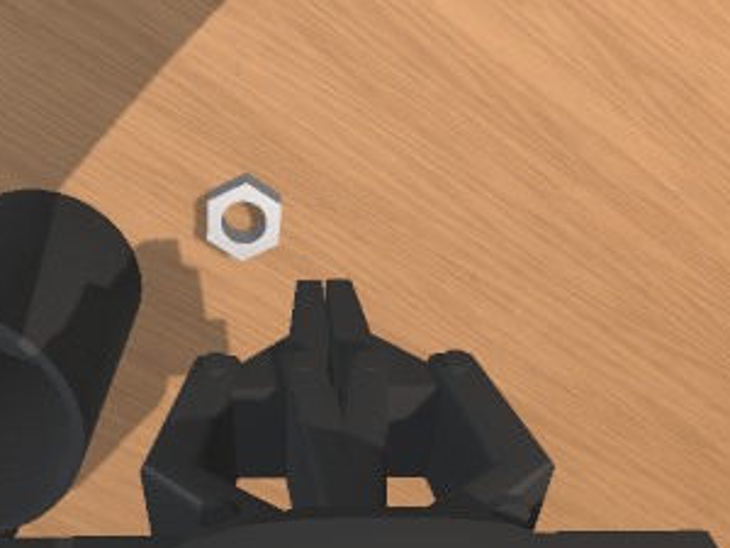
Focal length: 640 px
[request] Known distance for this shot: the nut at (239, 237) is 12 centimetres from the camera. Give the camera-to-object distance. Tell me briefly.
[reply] Depth: 12 centimetres.
